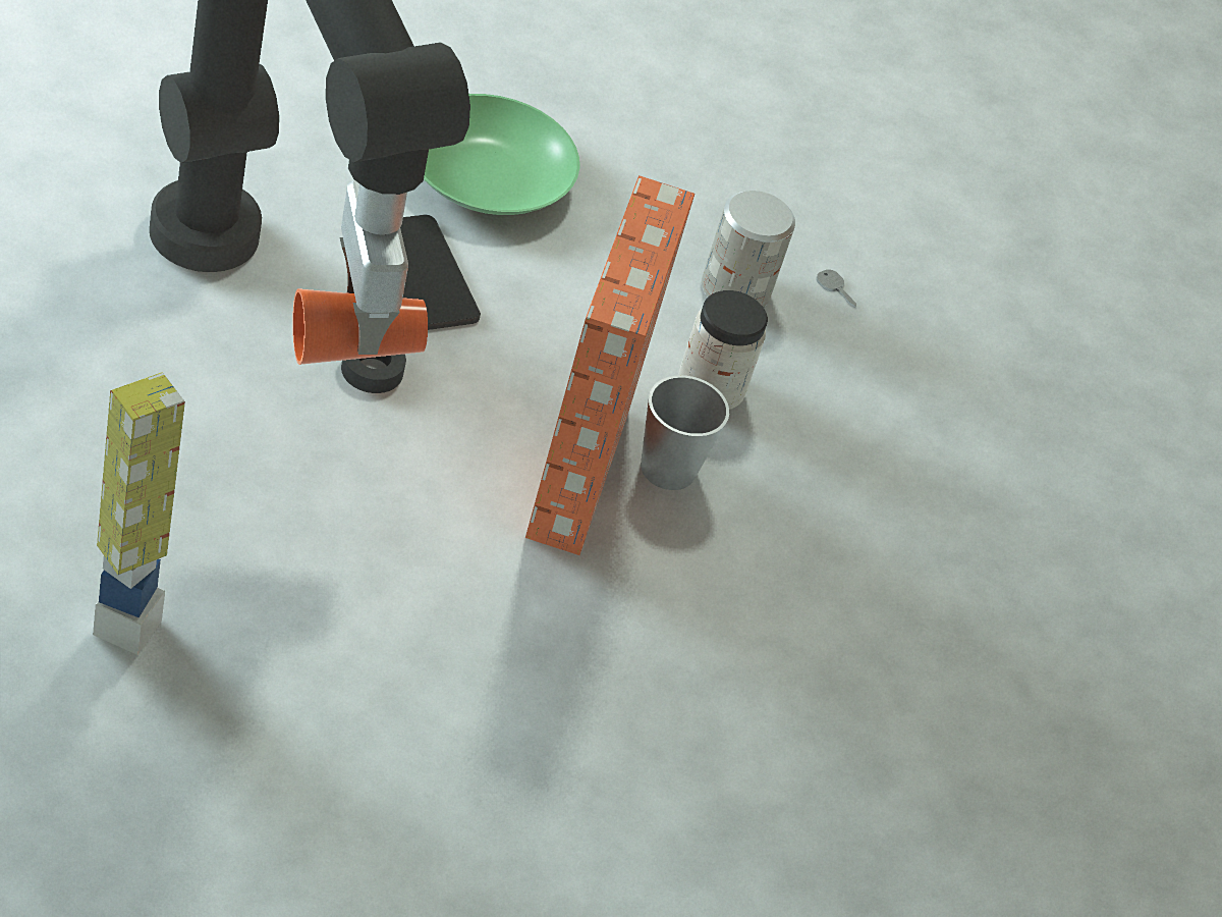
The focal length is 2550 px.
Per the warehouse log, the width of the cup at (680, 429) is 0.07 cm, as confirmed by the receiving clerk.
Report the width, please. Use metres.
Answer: Roughly 0.07 m. The 0.07 cm figure must have the wrong number or unit.
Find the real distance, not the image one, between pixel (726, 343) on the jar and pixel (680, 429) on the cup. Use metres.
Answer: 0.09 m
